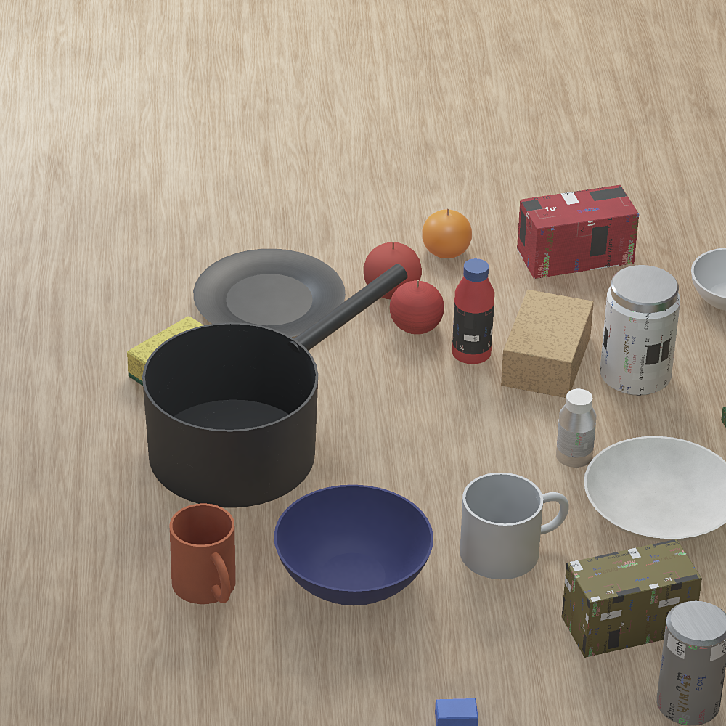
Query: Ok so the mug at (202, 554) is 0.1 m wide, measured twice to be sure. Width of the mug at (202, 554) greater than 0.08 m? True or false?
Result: True.
